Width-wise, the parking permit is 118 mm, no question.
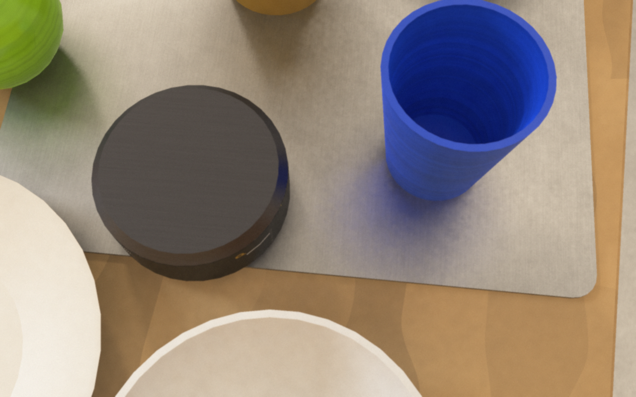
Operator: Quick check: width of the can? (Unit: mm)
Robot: 84
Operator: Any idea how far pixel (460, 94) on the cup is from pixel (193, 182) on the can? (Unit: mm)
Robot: 130
